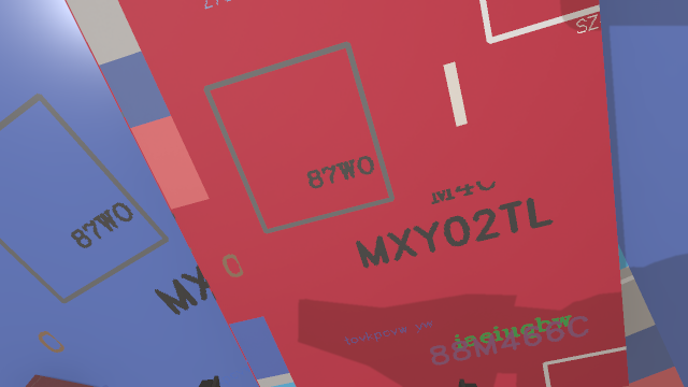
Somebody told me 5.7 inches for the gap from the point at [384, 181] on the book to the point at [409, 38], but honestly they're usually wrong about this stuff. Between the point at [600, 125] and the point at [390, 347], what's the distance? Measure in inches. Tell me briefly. Approximately 3.7 inches.
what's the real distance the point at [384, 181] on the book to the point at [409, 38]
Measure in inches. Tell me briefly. Roughly 1.5 inches in a straight line.
